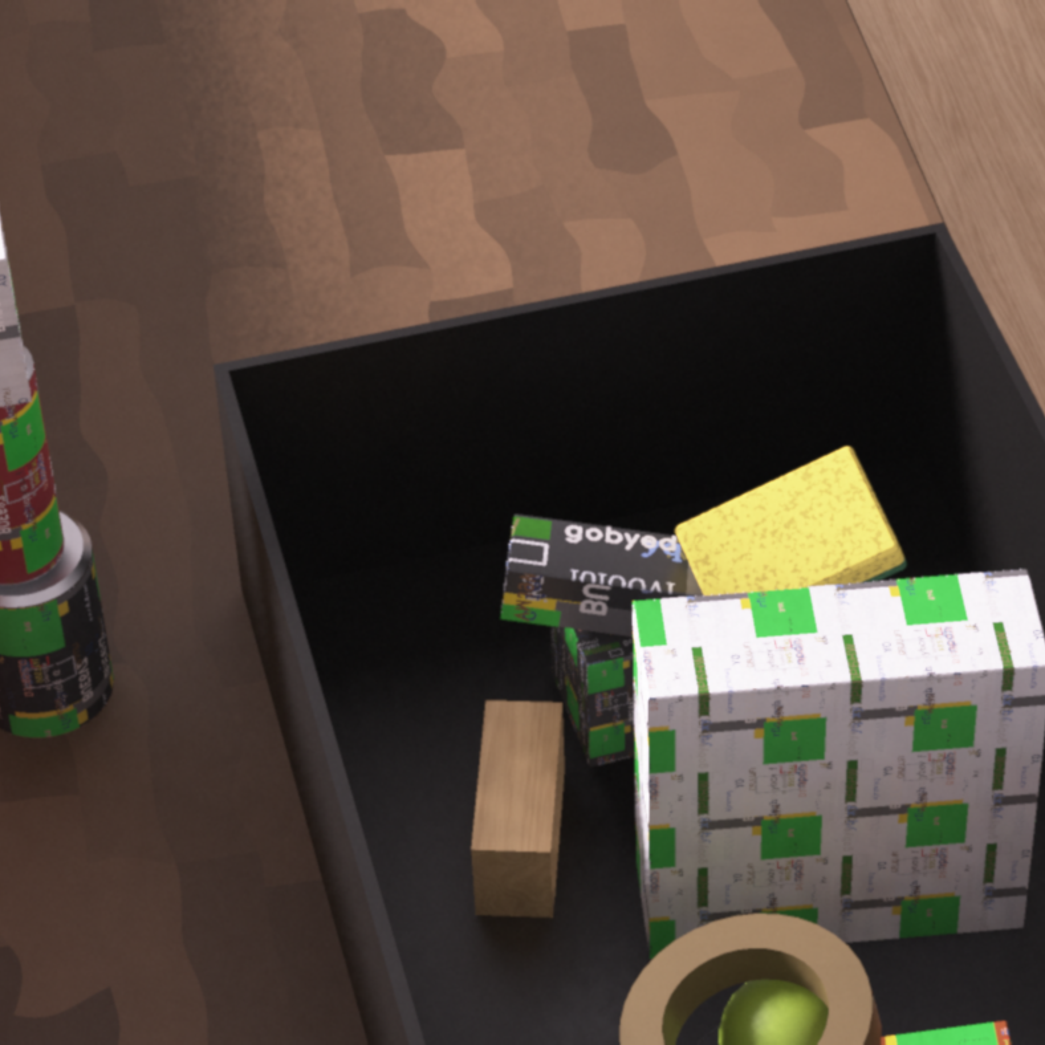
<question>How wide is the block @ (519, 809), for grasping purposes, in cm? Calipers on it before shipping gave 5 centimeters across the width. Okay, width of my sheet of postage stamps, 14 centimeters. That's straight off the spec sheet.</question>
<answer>5 centimeters.</answer>
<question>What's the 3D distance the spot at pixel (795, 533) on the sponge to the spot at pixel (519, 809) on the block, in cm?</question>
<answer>Roughly 23 centimeters.</answer>
